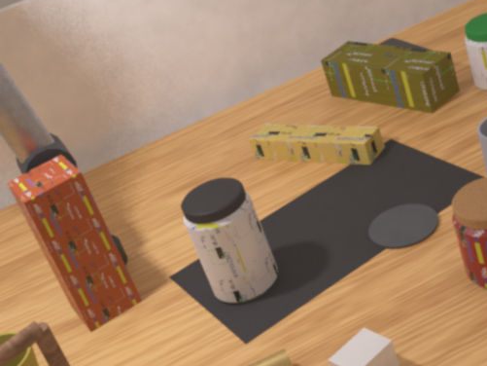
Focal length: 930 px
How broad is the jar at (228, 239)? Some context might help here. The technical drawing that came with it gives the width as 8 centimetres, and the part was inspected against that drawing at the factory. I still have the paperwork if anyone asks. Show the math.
Actual span = 8.0 cm, as given
Answer: 8.0 cm
